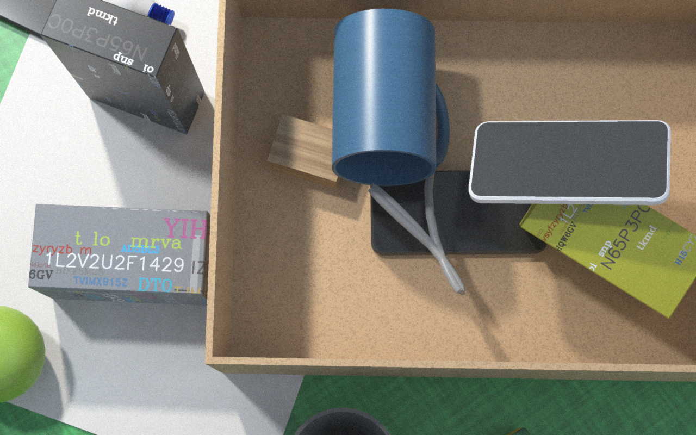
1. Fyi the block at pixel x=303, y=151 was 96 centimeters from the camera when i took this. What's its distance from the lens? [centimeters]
96 centimeters
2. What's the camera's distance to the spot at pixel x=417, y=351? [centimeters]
96 centimeters
